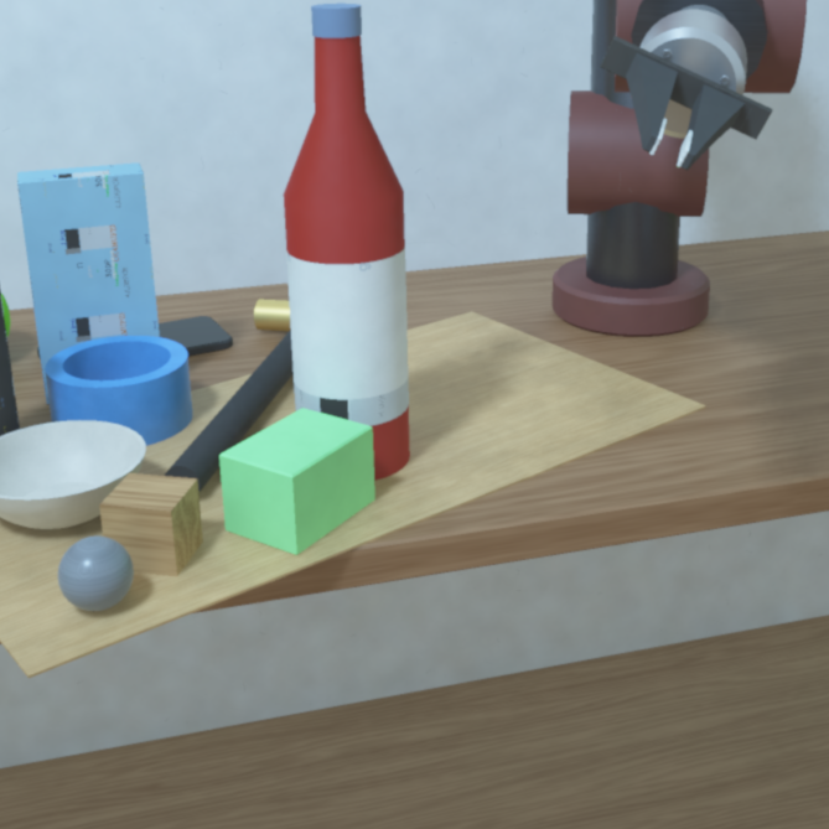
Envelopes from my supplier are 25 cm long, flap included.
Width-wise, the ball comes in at 3.8 cm.
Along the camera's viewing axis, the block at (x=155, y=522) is 69.1 cm out.
